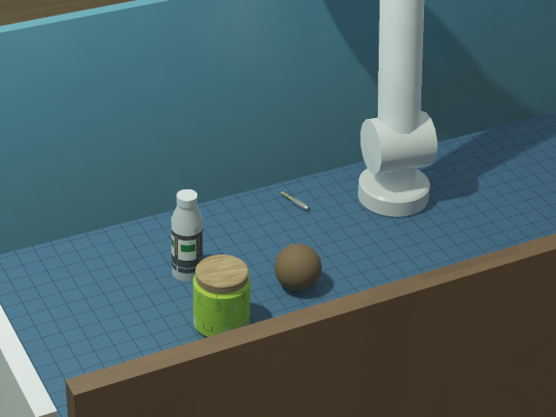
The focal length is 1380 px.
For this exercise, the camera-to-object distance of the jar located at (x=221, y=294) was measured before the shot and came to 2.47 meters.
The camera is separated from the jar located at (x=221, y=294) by 2.47 meters.
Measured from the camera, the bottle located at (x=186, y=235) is 2.61 meters away.
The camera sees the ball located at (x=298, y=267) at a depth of 2.6 meters.
